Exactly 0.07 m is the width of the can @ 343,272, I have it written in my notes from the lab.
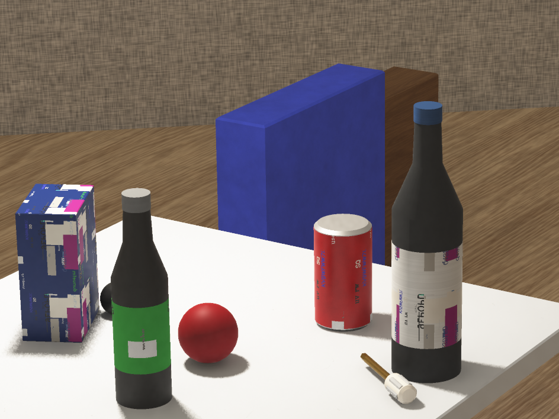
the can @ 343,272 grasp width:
0.07 m
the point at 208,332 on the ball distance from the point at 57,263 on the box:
0.21 m
